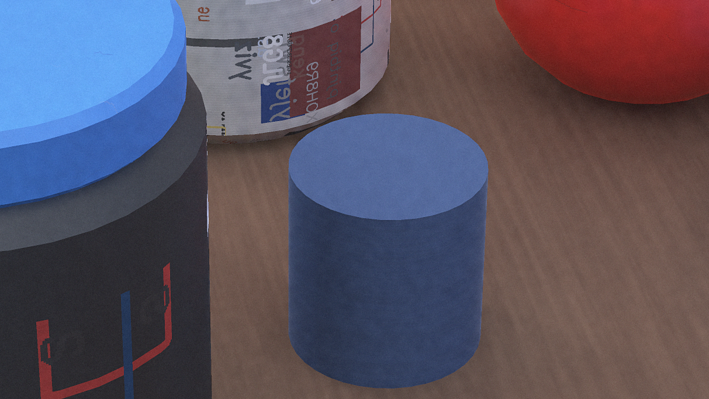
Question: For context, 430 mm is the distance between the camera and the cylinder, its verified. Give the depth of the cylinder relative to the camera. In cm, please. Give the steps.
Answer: Depth ≈ 43.0 cm (given)
Answer: 43.0 cm
